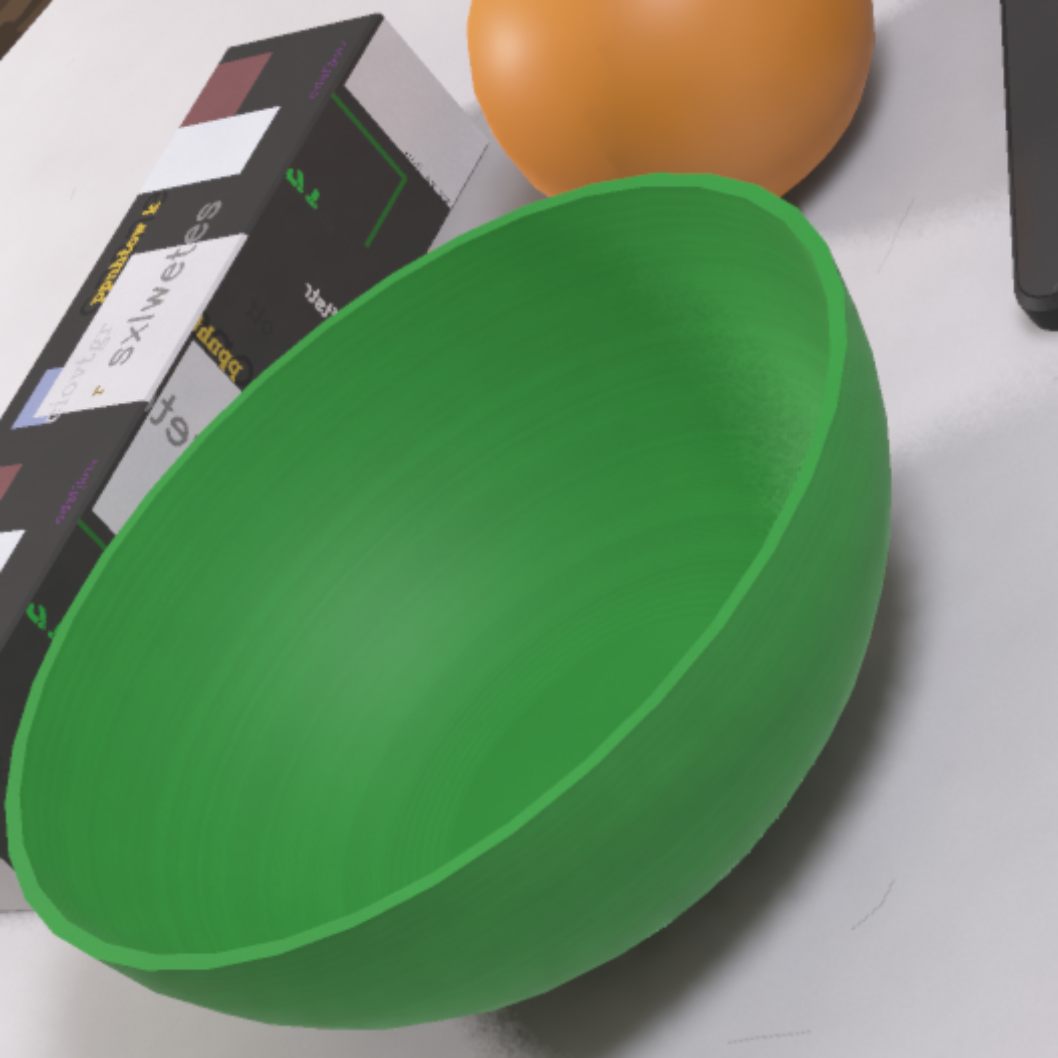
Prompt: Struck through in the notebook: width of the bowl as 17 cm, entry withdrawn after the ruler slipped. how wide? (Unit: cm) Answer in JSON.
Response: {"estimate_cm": 15.3}

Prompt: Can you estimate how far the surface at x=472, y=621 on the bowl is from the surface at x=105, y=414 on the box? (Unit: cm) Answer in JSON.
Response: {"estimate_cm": 11}

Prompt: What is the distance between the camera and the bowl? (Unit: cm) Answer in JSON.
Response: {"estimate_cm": 85.2}

